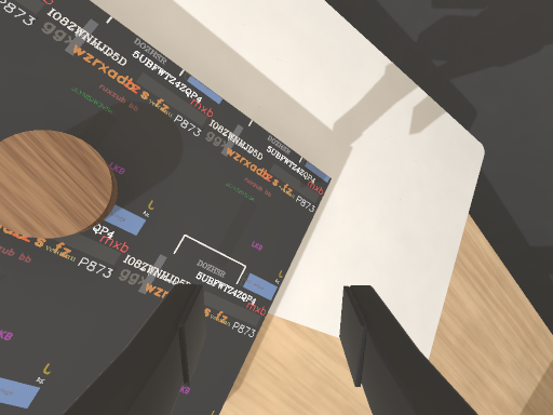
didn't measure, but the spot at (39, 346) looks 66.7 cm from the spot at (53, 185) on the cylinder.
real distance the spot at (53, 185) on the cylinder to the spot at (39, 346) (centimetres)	8
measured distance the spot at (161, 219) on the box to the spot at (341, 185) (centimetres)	15.7
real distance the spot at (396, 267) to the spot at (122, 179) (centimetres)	24.8
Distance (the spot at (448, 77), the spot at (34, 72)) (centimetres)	55.1
